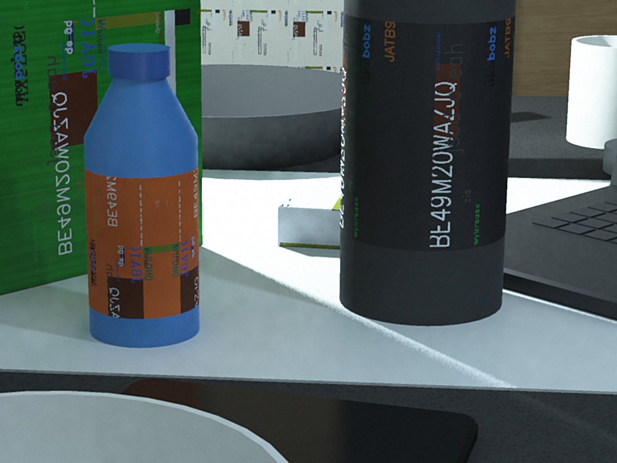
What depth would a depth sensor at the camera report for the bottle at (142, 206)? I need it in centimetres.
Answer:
71 cm.
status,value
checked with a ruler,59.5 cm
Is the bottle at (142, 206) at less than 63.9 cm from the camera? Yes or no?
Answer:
Yes.
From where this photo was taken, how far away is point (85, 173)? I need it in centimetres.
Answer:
60.7 cm.
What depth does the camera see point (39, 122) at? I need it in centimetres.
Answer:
67.2 cm.
